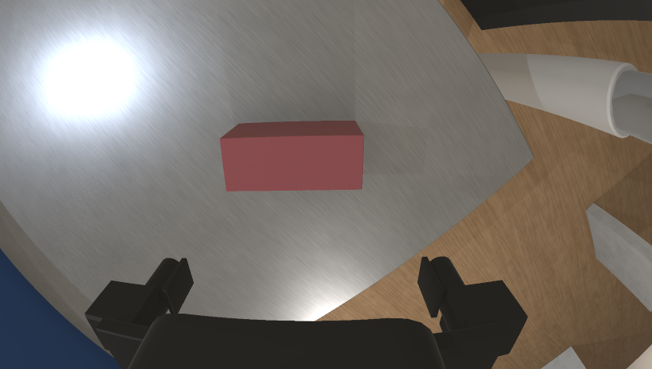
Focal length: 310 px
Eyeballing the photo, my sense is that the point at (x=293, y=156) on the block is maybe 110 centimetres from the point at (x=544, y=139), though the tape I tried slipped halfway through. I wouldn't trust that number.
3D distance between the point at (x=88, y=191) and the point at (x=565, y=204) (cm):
143.8
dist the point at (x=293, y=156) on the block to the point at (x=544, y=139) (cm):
105.2
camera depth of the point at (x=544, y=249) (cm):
106.7
